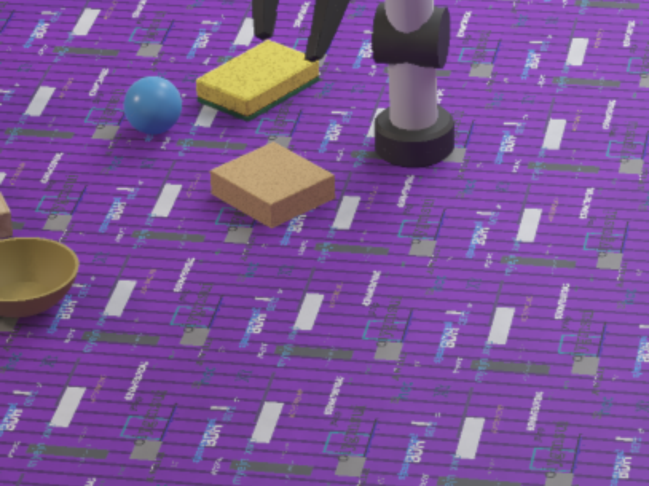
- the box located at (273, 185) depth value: 2.92 m
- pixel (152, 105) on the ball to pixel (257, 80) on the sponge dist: 0.12 m
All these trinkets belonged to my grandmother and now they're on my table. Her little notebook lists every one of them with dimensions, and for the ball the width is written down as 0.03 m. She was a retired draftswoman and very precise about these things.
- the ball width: 0.03 m
